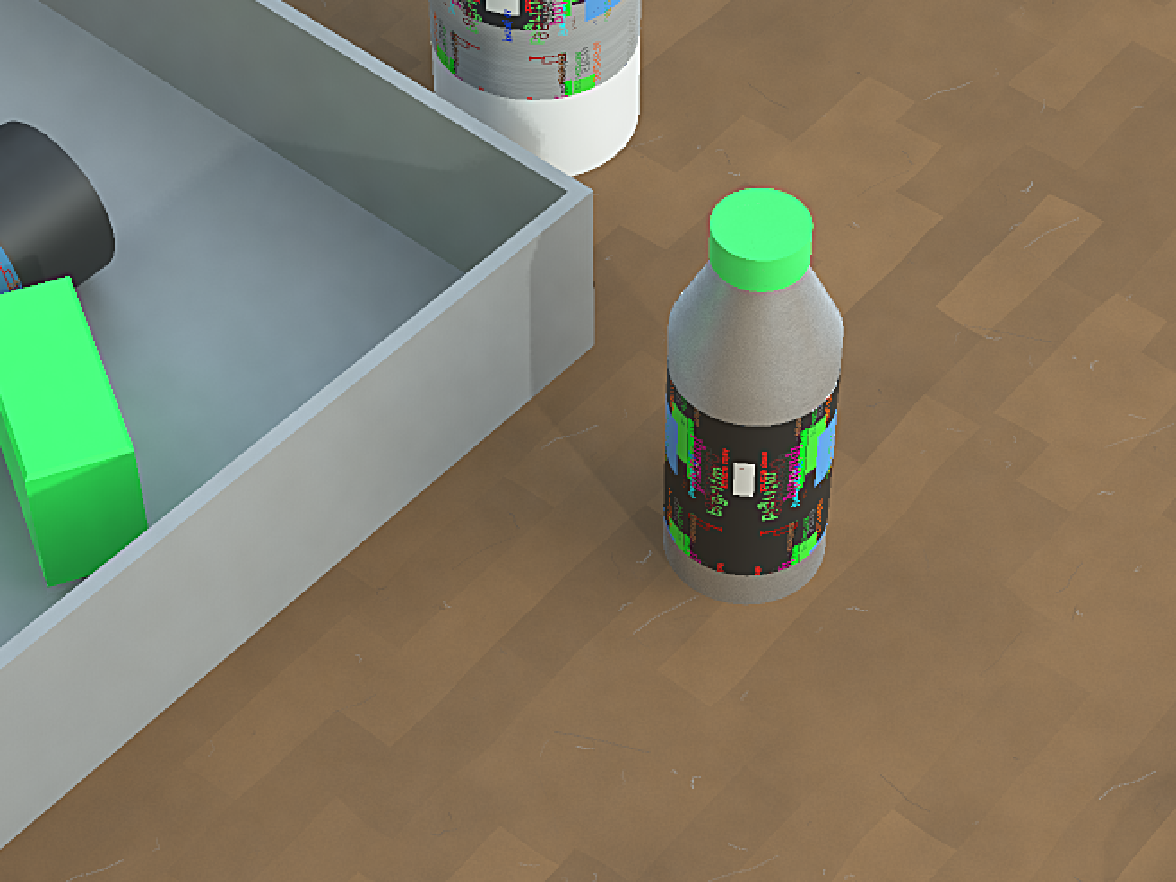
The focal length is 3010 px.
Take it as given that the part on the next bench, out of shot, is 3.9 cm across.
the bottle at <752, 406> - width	5.1 cm
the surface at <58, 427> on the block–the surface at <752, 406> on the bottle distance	21.9 cm
